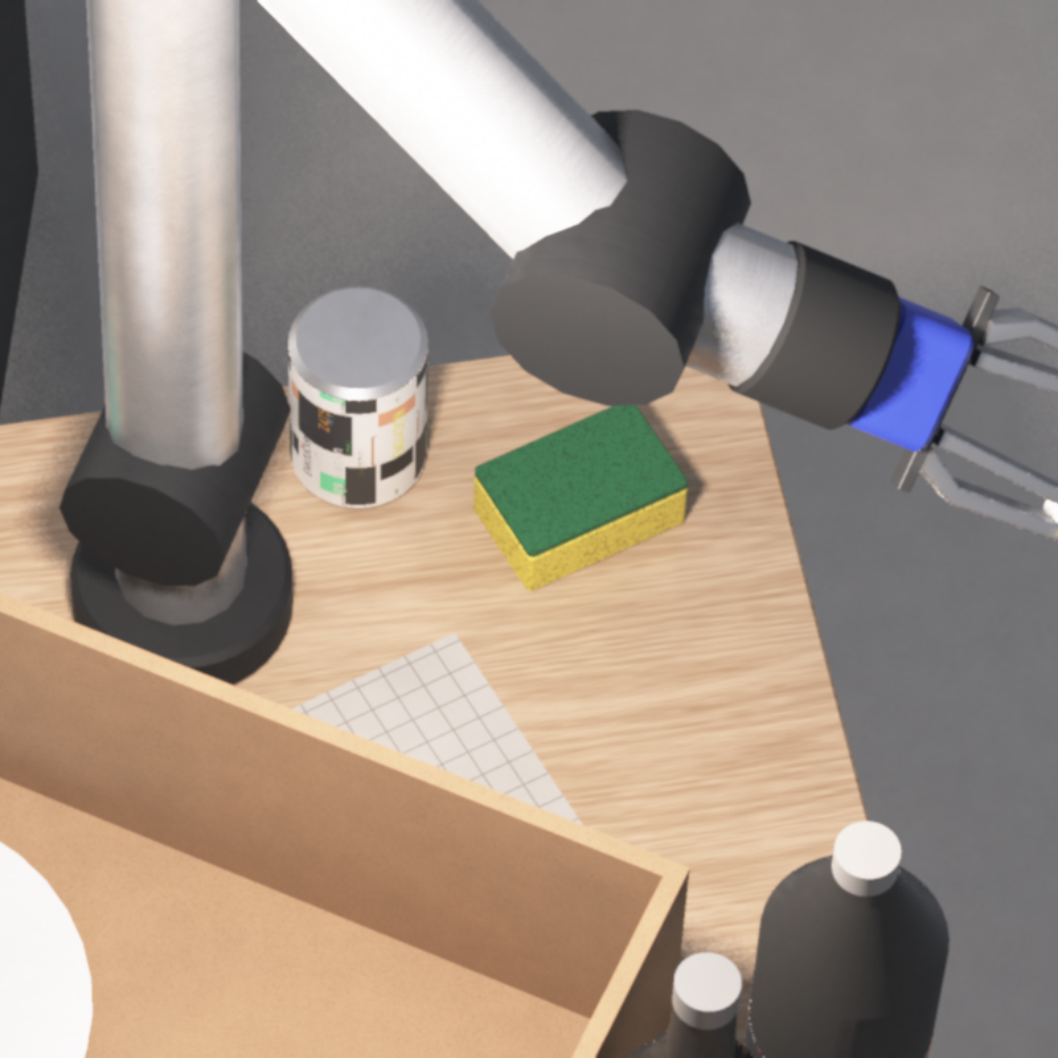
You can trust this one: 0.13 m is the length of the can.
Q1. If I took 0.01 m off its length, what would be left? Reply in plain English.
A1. Going by the figure you gave, it's 0.12 m.

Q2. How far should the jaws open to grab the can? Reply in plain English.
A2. The physical width of the can comes out to 0.07 m.

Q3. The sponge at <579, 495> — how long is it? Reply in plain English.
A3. The true length of the sponge at <579, 495>, not its pixel size, is 0.11 m.

